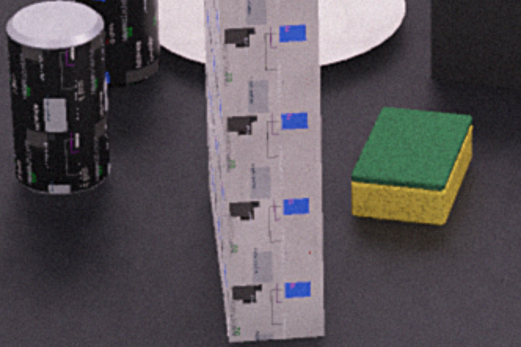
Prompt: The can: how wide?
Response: 6cm

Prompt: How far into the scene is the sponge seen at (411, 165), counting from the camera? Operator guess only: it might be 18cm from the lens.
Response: 236cm

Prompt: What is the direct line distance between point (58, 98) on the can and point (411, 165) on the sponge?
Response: 24cm

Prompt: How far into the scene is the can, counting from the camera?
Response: 235cm

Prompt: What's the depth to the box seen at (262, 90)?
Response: 214cm

